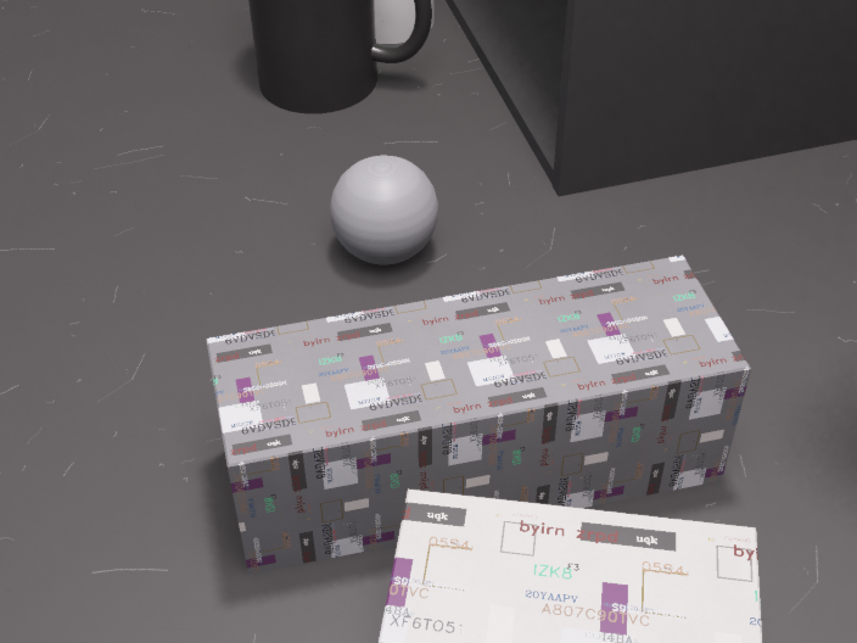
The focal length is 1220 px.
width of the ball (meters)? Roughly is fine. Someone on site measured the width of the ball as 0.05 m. 0.05 m
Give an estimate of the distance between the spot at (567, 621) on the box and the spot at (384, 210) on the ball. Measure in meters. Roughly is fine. 0.24 m
